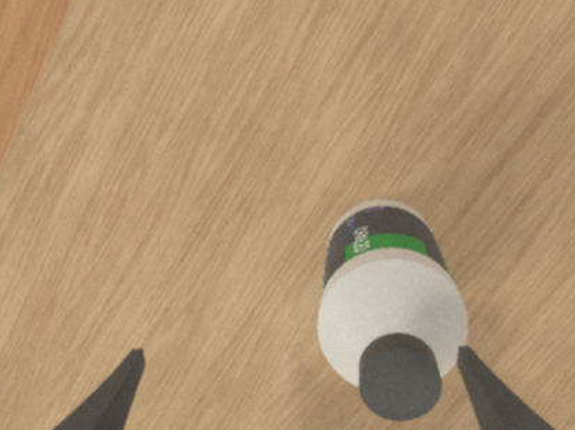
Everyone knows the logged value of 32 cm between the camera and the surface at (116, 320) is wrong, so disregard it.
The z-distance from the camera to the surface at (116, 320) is 38.4 cm.
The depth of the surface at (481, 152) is 33 cm.
